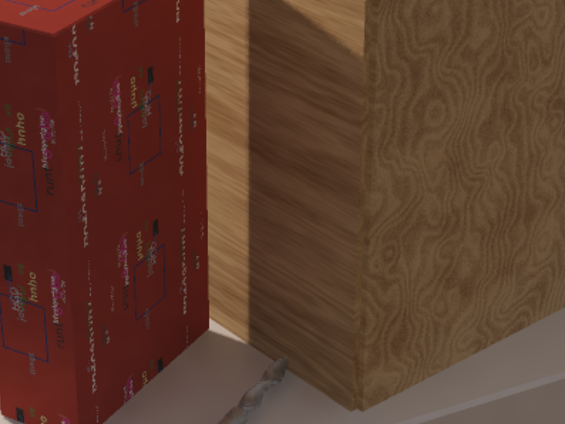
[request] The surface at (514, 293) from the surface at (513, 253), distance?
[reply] 0.022 m.
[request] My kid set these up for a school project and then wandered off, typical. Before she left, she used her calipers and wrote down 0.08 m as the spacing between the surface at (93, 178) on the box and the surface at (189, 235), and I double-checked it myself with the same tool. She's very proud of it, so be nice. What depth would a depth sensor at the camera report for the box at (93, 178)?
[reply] 0.575 m.
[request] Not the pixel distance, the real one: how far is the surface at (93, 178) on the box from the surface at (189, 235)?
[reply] 0.08 m.
